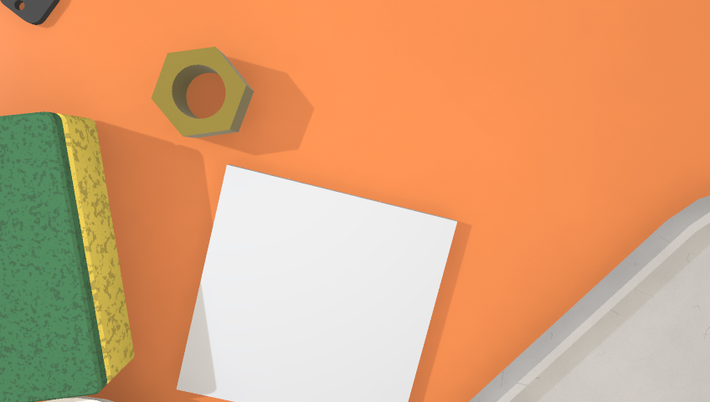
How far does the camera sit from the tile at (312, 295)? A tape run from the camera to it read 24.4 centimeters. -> The stated value is 24.4 centimeters.
